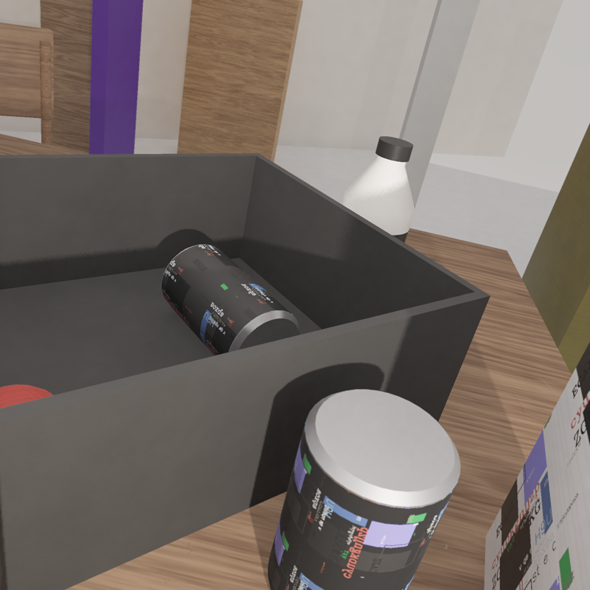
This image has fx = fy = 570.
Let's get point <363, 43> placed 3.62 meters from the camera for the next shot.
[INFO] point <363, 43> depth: 4.144 meters
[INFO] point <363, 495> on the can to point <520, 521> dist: 0.125 meters
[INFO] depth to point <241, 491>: 0.337 meters
